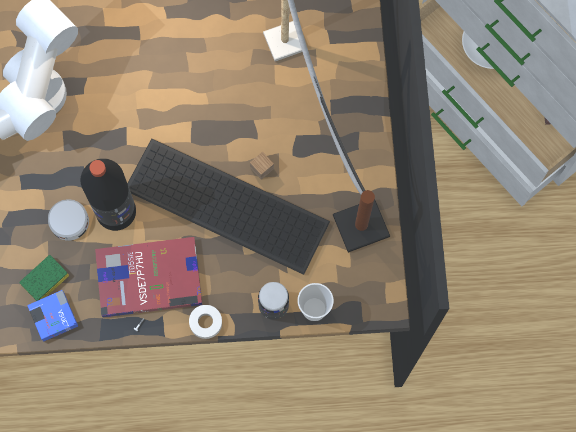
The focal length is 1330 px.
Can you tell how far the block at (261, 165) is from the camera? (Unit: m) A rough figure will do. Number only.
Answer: 2.9
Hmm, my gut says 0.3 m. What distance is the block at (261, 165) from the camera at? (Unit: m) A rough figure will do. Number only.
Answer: 2.9
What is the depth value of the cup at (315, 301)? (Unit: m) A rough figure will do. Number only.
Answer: 2.8
